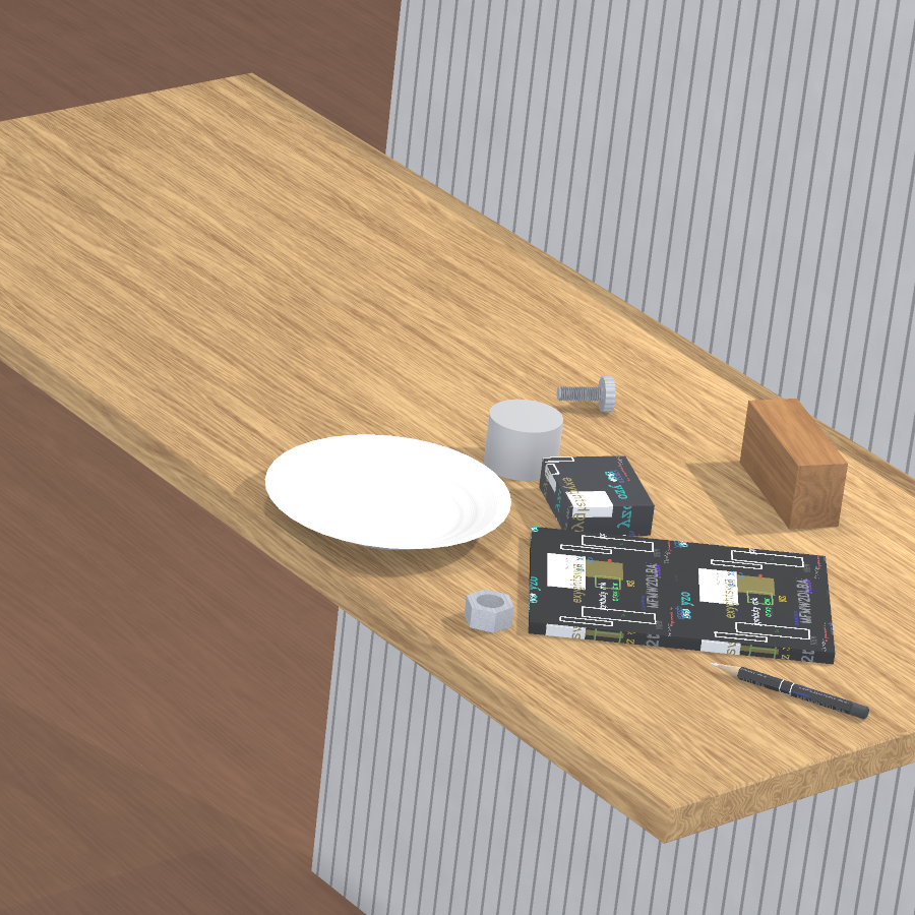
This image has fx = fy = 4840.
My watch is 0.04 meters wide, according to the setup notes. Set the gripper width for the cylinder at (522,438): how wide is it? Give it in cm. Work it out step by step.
Distance from the camera ≈ 378.4 cm
Edges: (487, 435), (560, 444)
Size in the image = √((560 - 487)² + (444 - 435)²) = 74 px
True size = distance from the camera × size in the image / focal length = 378.4 × 74 / 4840 = 5.8 cm
